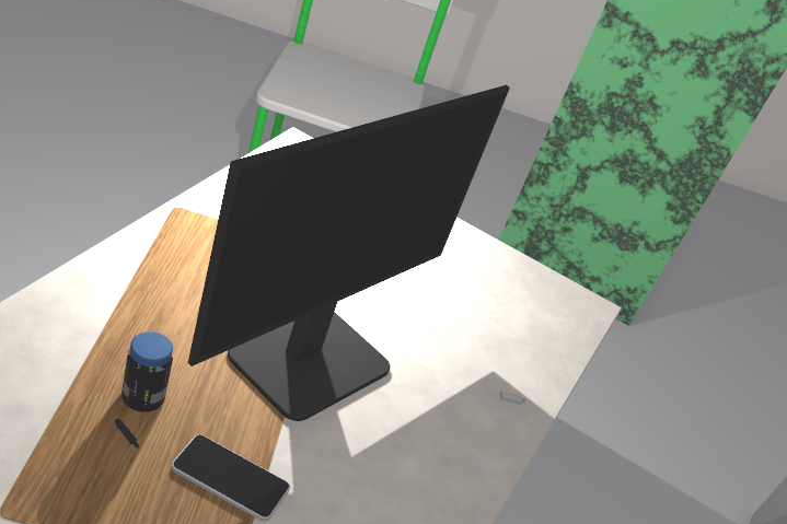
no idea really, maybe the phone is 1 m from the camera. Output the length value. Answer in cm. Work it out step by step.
Distance from the camera ≈ 123.5 cm
Endpoints: (183, 450), (279, 504)
Size in the image = √((279 - 183)² + (504 - 450)²) = 110 px
Focal length ≈ 940 px
True size = distance from the camera × size in the image / focal length = 123.5 × 110 / 940 = 14.5 cm
